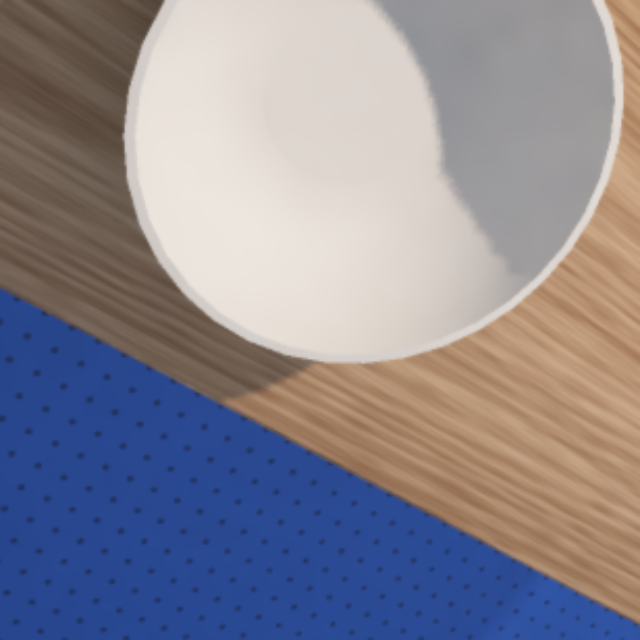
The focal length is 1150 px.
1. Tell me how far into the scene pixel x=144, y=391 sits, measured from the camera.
~49.5 in
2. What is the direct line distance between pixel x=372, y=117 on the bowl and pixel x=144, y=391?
~36.3 in
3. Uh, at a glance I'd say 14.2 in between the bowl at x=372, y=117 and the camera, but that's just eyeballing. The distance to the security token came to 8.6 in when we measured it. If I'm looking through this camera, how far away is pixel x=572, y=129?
~14.2 in
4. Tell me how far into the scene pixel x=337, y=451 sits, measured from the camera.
~17.1 in
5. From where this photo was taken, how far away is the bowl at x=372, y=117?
~14.5 in
